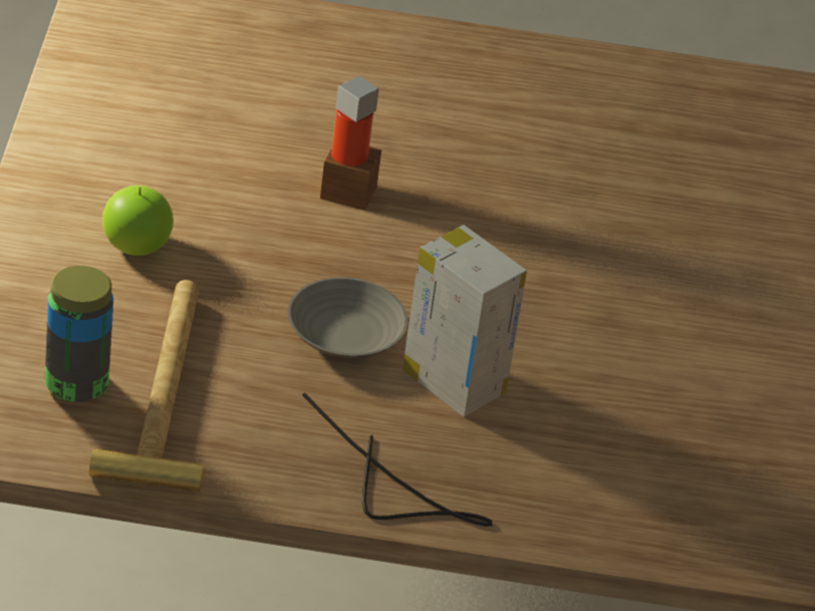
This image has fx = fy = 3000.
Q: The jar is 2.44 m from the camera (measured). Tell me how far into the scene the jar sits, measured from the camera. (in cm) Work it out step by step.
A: Distance = 244.0 cm (from the question)
No estimate is needed, so the answer is 244.0 cm.
